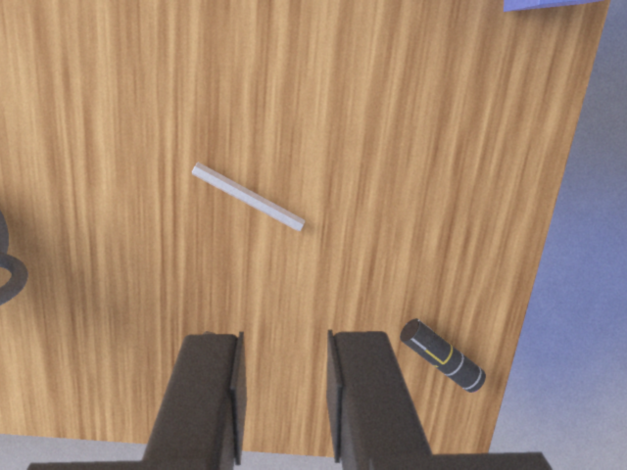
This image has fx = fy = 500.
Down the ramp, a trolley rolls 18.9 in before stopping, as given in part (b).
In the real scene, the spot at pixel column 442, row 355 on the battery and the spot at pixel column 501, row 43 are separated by 8.5 in, point to point.
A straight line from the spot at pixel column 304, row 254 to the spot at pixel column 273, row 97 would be 4.4 in long.
